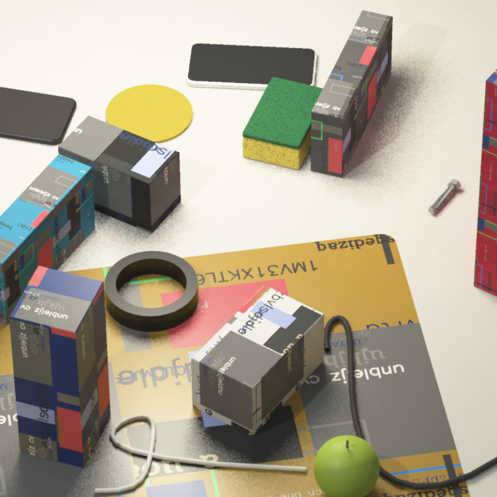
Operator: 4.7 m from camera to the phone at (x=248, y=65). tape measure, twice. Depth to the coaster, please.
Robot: 4.63 m
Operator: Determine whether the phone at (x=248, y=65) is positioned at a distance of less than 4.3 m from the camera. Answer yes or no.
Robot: no
